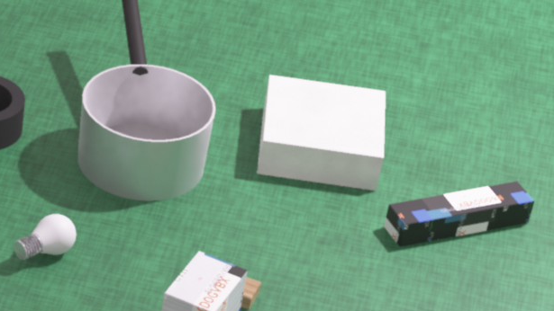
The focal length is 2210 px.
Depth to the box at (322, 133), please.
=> 2.85 m
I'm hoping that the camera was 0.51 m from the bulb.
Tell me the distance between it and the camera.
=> 2.68 m
